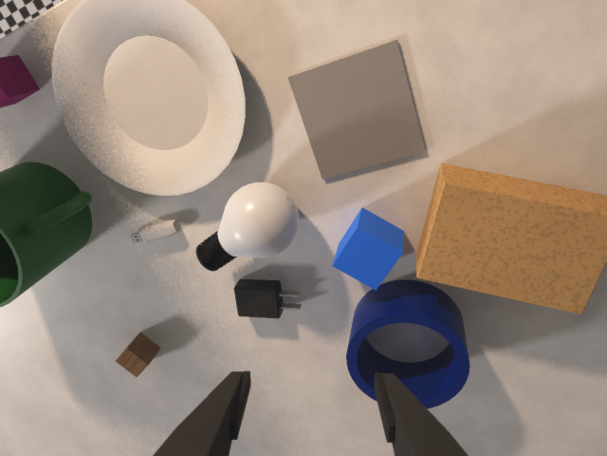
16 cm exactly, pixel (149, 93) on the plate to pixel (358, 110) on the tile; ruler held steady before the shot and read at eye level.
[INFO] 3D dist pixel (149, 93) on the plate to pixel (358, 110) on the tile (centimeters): 16
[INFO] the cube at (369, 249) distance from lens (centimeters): 35
